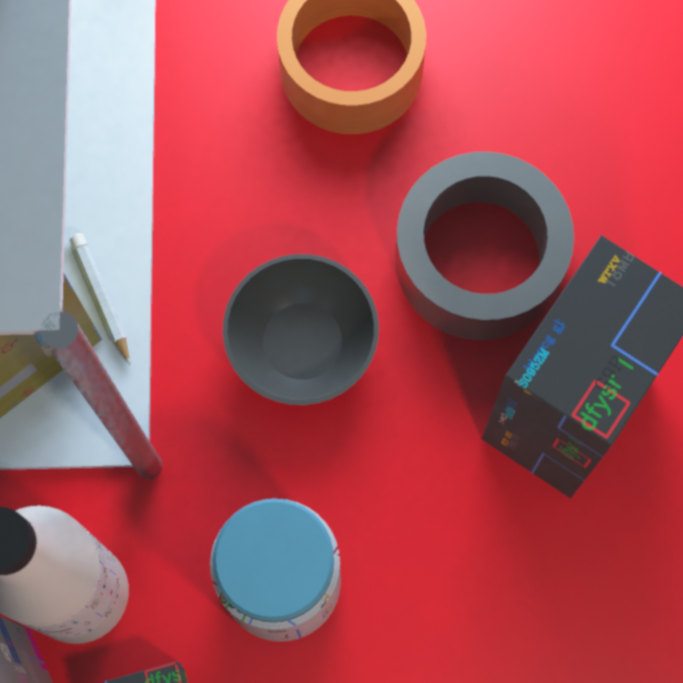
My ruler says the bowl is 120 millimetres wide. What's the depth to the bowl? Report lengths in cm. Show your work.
Physical span = 12.0 cm, as given
Opposite edges: (222, 329), (378, 329)
Span in pixels = 378 − 222 = 156 px
Focal length ≈ 1630 px
Depth = focal length × physical span ÷ span in pixels = 1630 × 12.0 ÷ 156 = 125.4 cm
